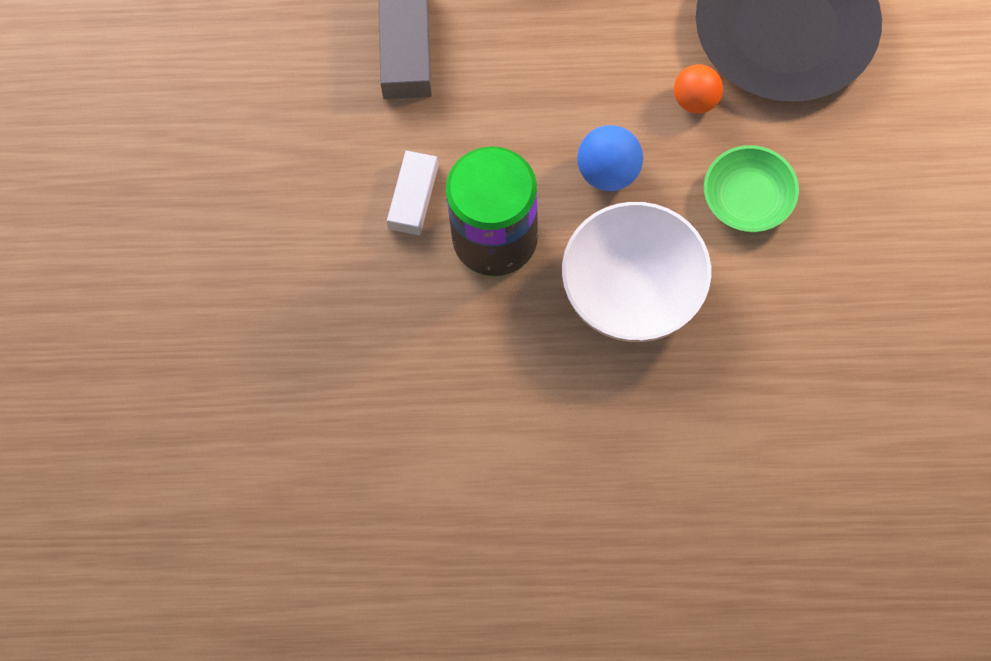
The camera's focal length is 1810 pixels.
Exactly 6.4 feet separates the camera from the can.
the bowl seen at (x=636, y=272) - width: 0.5 feet.
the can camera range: 6.4 feet.
